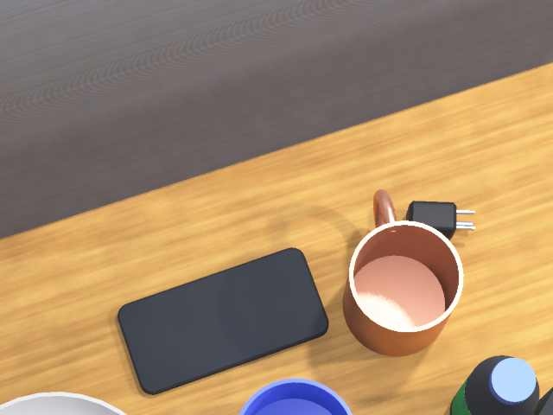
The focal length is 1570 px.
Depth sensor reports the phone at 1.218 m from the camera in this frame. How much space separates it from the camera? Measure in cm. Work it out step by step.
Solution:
Distance = 121.8 cm (as stated)
Answer: 121.8 cm
